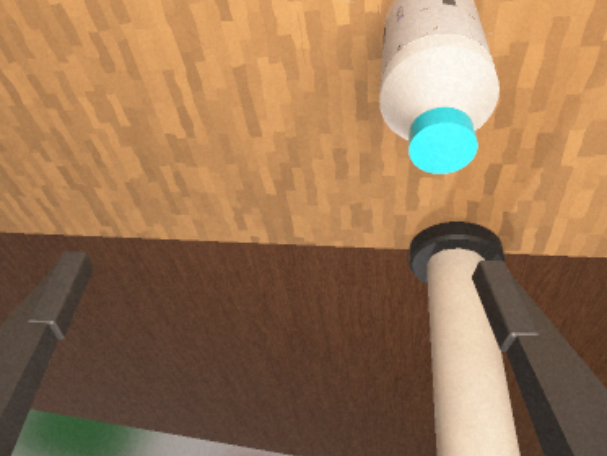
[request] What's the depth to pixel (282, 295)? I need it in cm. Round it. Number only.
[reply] 233
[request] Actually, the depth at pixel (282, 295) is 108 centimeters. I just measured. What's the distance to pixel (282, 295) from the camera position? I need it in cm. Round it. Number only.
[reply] 108
